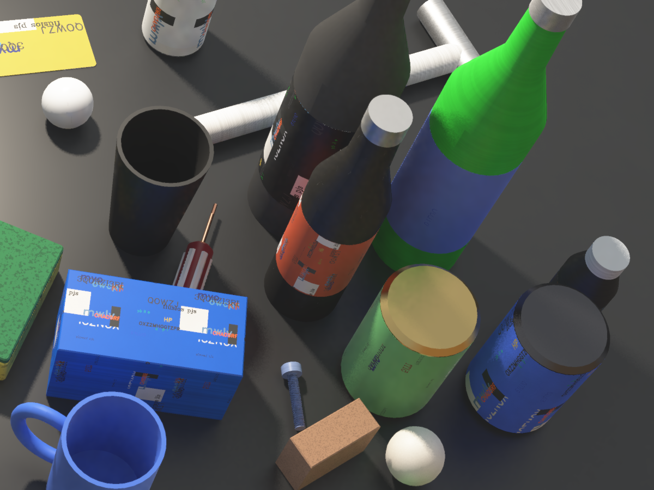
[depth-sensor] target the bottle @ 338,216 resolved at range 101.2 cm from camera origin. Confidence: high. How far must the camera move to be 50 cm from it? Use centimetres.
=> 51.2
